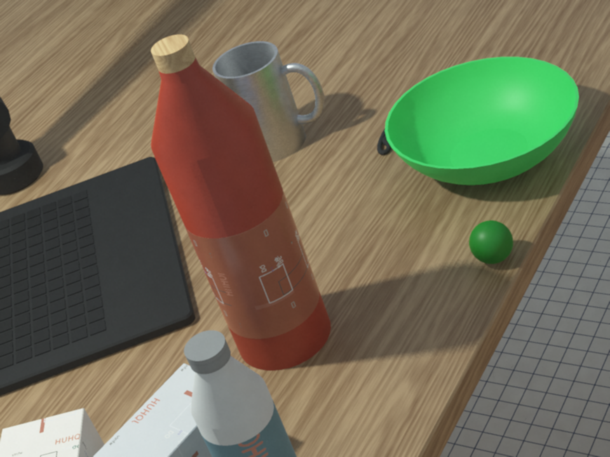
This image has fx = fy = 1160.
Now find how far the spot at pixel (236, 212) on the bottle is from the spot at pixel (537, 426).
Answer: I get 106.8 cm.
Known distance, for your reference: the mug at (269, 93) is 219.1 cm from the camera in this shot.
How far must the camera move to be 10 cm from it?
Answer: Going by the figure you gave, it's 209.1 cm.
